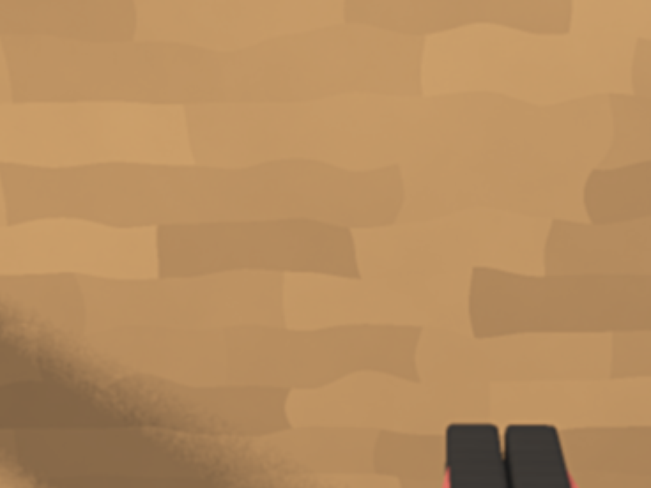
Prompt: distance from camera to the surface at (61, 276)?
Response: About 30cm

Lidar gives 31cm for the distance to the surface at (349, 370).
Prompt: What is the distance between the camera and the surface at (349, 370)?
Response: 31cm

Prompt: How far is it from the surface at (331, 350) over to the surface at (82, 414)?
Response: About 10cm

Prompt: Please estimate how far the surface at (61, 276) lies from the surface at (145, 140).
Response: About 6cm

